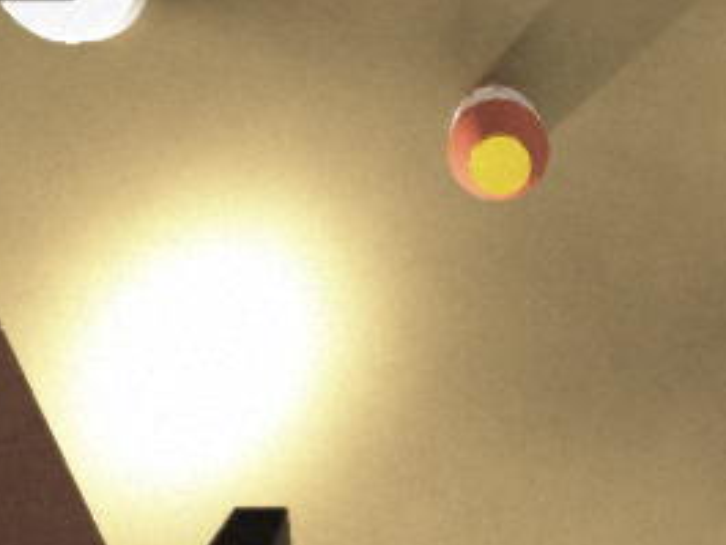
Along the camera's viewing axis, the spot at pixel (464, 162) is 13.8 in out.
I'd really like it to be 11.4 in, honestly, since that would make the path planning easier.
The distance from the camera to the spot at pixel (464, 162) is 13.8 in.
